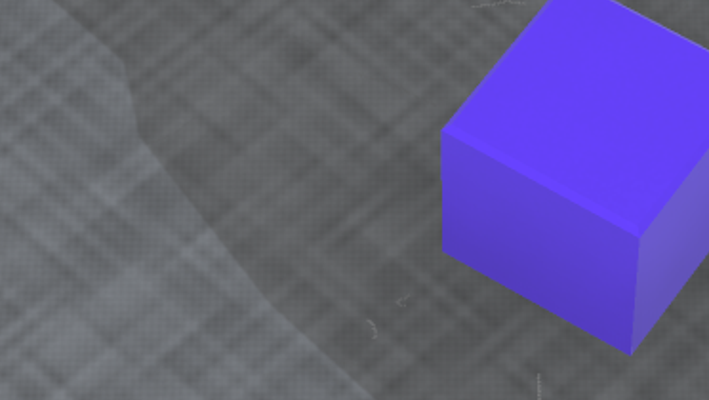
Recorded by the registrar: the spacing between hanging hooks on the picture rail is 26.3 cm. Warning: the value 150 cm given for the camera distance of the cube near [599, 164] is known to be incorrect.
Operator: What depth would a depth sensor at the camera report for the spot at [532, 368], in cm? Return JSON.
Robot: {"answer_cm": 50.4}
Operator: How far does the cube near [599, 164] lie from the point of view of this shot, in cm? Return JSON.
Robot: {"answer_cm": 48.4}
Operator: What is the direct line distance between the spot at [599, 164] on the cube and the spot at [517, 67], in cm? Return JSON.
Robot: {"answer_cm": 2}
